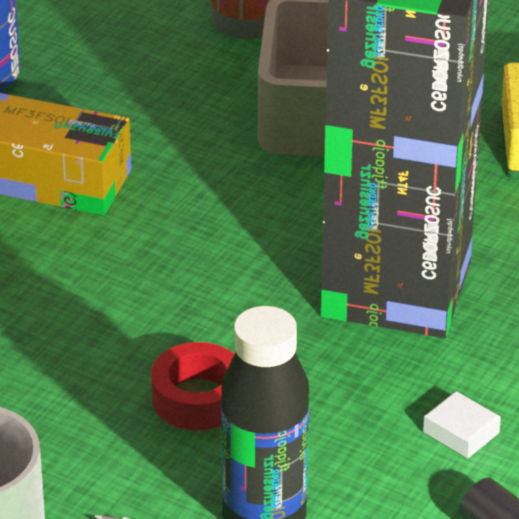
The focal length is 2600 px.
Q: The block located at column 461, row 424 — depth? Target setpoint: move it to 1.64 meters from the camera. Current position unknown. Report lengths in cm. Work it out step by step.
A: Physical size ≈ 3.3 cm
Endpoints: (435, 408), (489, 440)
Size in the image = √((489 - 435)² + (440 - 408)²) = 63 px
Depth = focal length × physical size / size in the image = 2600 × 3.3 / 63 = 136.2 cm
